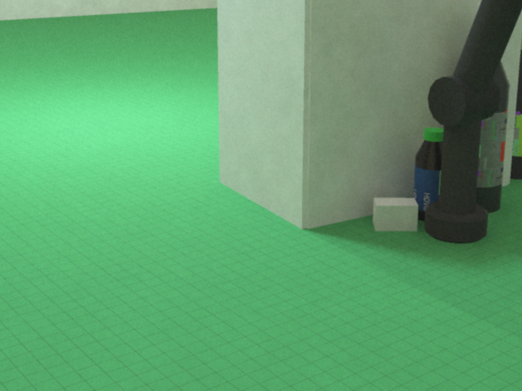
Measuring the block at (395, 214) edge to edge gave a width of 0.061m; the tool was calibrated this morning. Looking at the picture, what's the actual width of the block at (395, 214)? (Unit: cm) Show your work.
Actual size = 6.1 cm (from the question)
Answer: 6.1 cm
